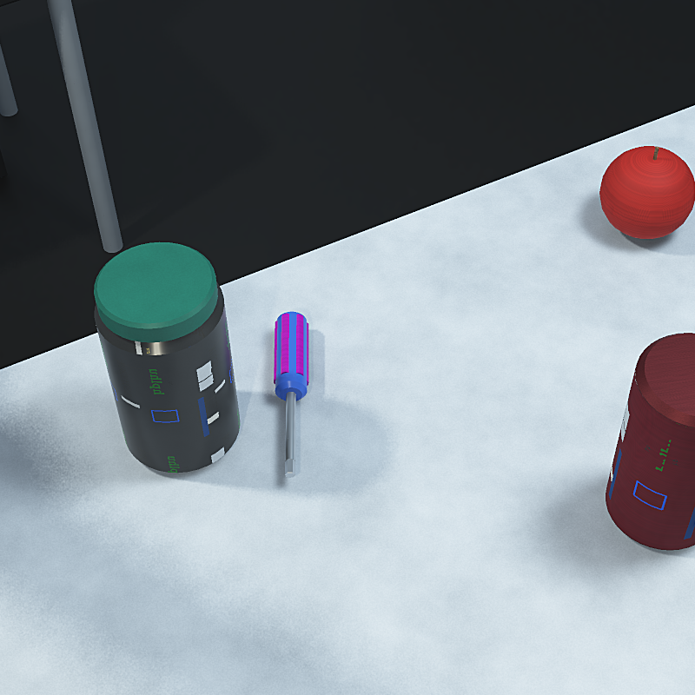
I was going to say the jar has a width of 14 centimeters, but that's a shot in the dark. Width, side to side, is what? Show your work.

Depth: about 69.1 cm
Opposite edges: (108, 372), (230, 341)
Size in the image = sqrt((230 - 108)^2 + (372 - 341)^2) = 126 px
Focal length: about 1230 px
Real size = depth * size in the image / focal length = 69.1 * 126 / 1230 = 7.1 cm
